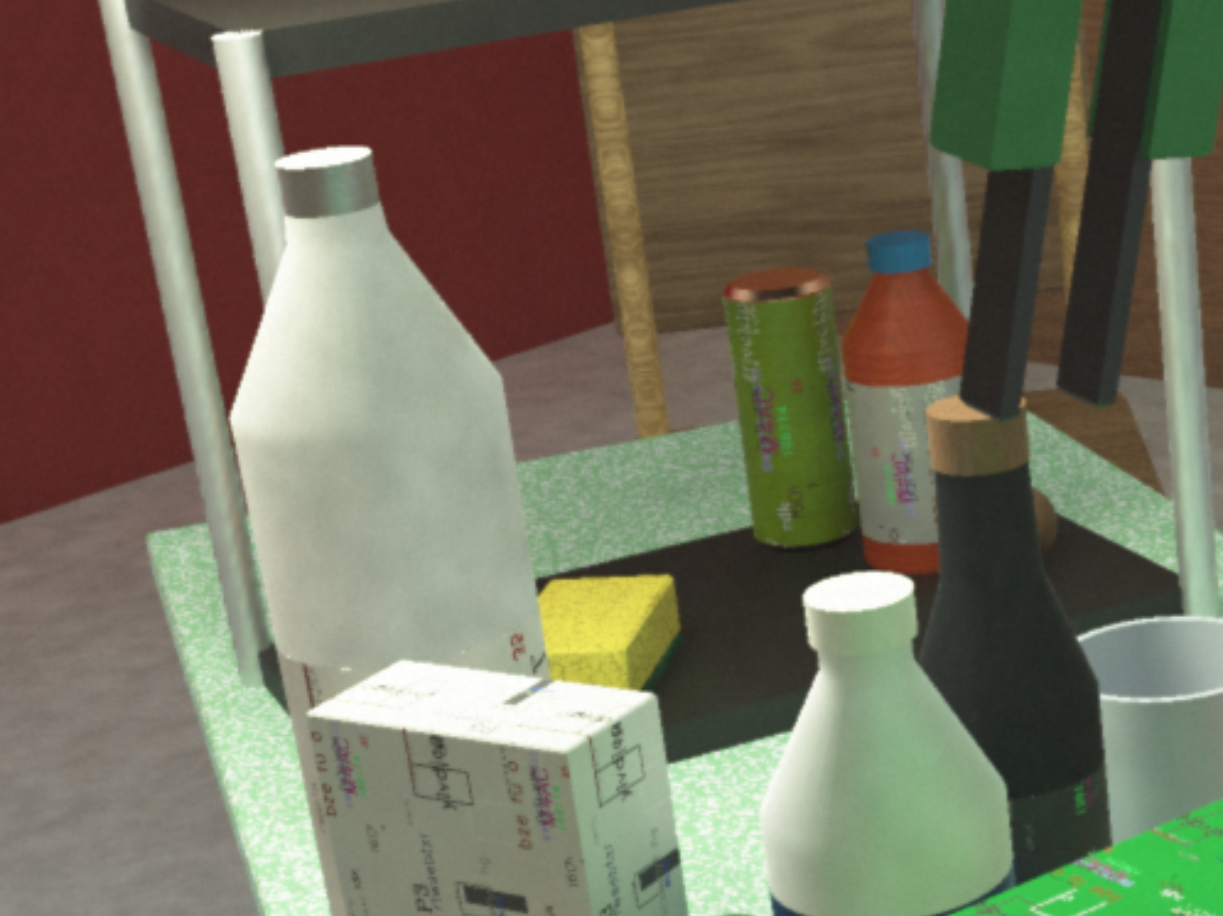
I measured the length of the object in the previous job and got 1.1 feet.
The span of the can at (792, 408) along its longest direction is 0.5 feet.
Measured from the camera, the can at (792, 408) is 4.5 feet away.
